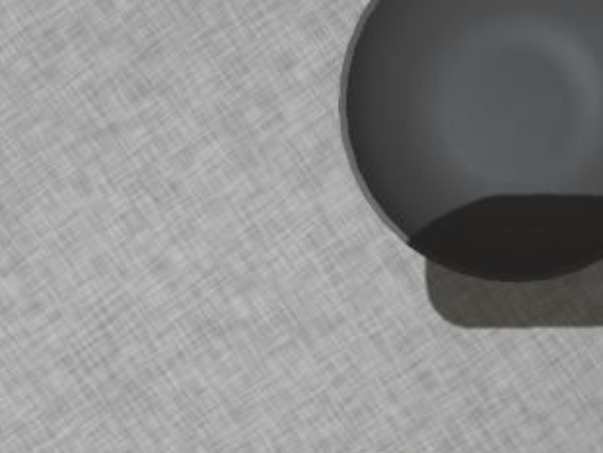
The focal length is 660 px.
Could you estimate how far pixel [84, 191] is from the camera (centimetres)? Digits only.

34

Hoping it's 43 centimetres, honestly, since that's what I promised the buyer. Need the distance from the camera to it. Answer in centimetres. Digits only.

34

